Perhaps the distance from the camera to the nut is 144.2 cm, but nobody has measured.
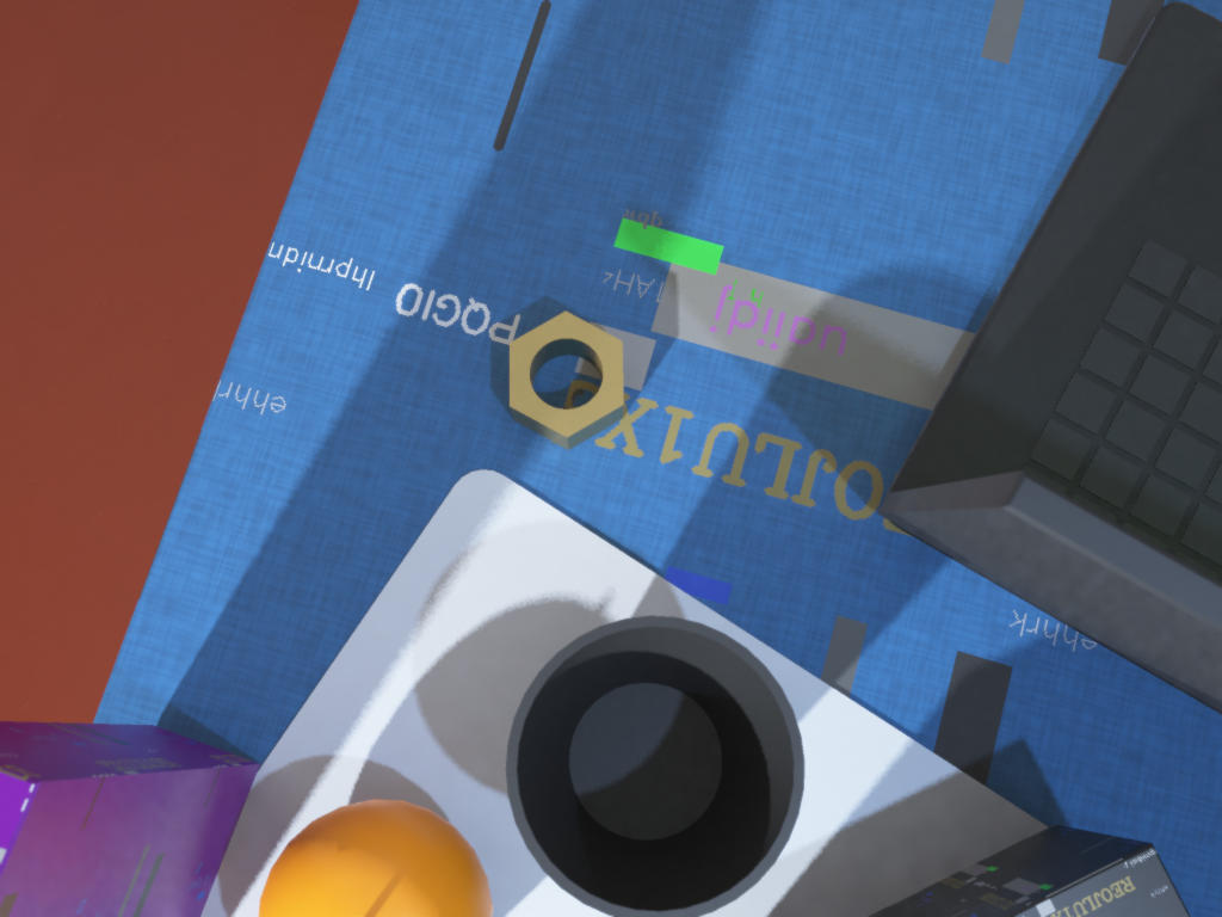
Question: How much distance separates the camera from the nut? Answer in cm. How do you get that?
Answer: Actual size ≈ 3.8 cm
Edge pixels: (510, 380), (622, 380)
Apparent size = 622 - 510 = 112 px
Focal length ≈ 1310 px
Distance from the camera = focal length · actual size / apparent size = 1310 · 3.8 / 112 = 44.4 cm
